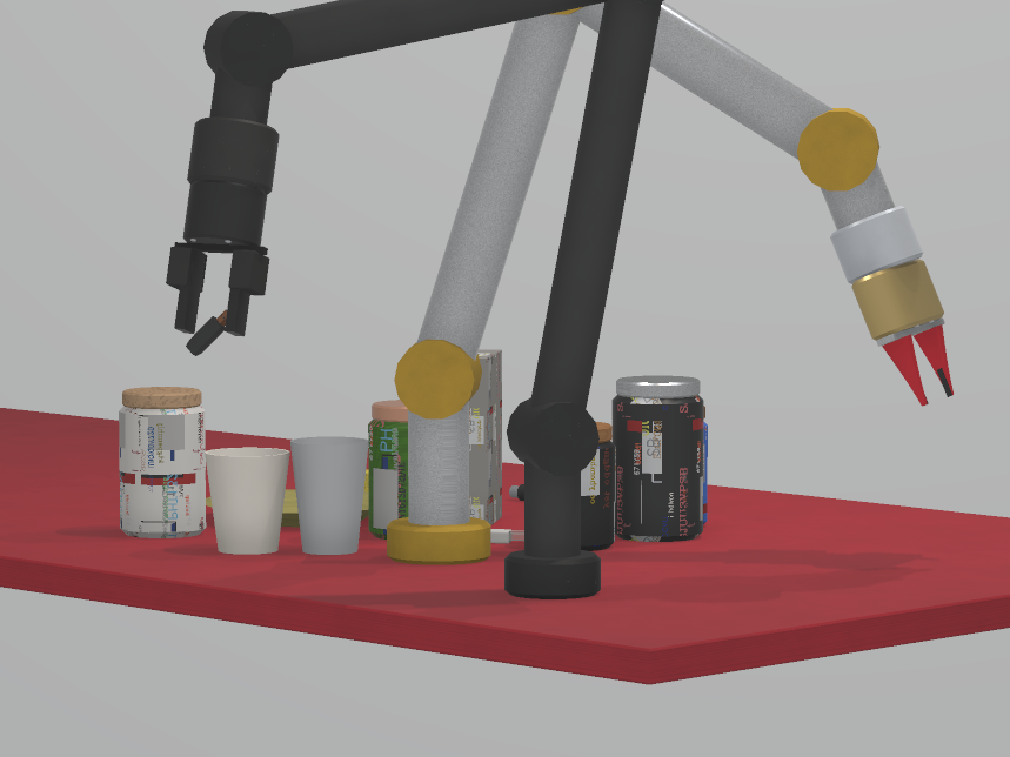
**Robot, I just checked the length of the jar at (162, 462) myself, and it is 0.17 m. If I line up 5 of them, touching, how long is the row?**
That comes to 0.85 m.

